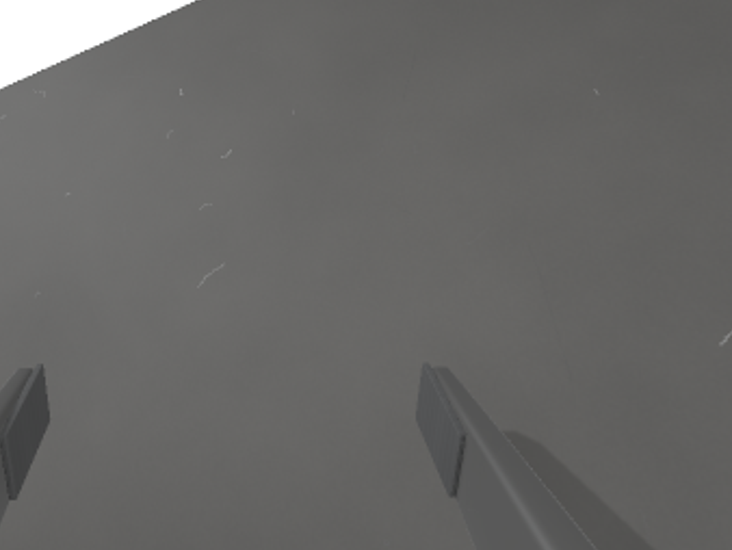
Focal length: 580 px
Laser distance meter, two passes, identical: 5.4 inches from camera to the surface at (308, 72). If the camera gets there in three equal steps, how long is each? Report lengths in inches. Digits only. 1.8
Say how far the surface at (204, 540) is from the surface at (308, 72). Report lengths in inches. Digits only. 4
